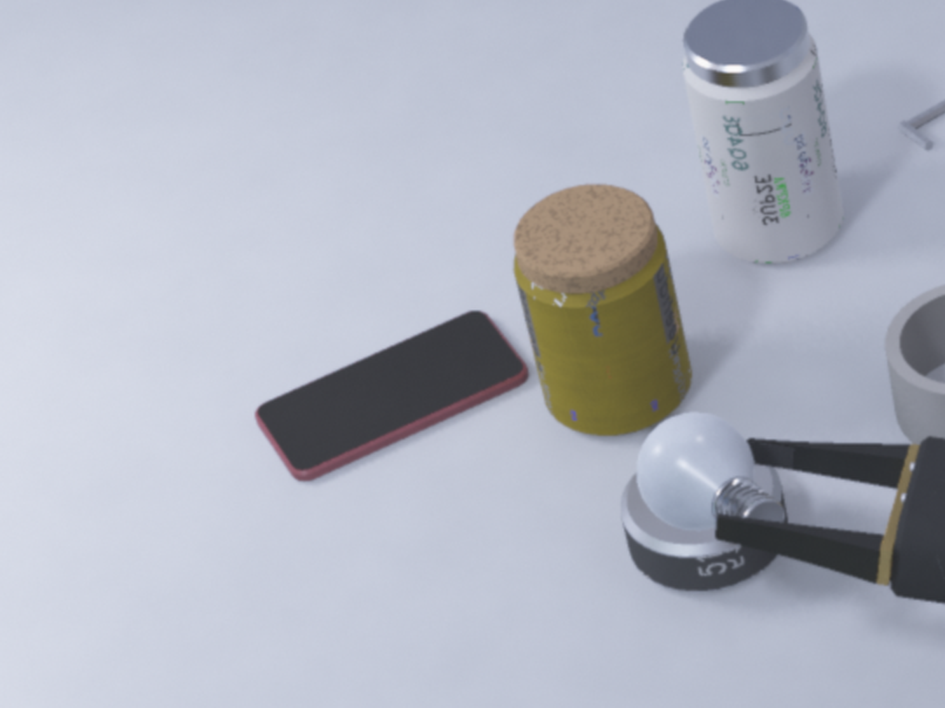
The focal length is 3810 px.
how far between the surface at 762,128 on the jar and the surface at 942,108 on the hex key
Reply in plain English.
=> Roughly 0.18 m.
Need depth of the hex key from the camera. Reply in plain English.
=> Estimated at 2.24 m.
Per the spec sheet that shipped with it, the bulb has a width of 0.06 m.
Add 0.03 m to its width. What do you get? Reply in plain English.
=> That comes to 0.09 m.
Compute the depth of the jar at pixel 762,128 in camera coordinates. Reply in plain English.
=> The depth is 2.18 m.
